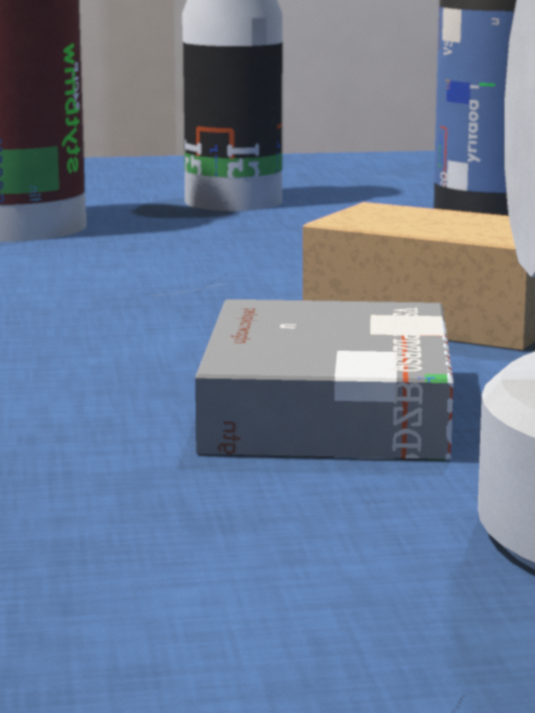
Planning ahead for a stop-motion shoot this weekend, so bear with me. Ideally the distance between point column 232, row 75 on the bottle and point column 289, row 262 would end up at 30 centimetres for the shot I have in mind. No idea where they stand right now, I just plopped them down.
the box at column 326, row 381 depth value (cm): 42
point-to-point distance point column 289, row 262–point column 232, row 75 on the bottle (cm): 12
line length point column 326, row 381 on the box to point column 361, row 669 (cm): 12
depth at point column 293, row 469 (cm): 41
